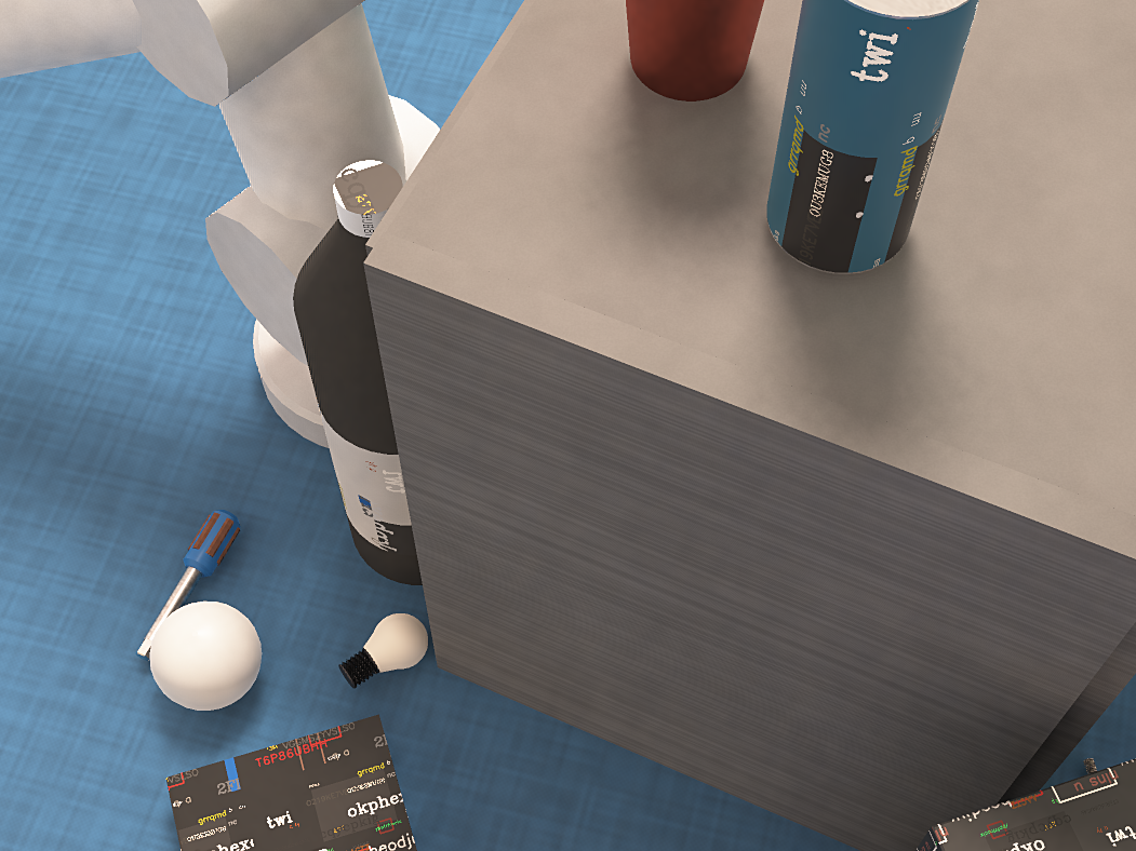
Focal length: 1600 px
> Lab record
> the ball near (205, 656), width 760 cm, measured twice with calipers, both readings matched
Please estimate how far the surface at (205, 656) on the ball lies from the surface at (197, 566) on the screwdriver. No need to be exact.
9 cm
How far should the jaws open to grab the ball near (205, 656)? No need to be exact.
It looks closer to 6 cm, so I'd double-check that 760 cm.
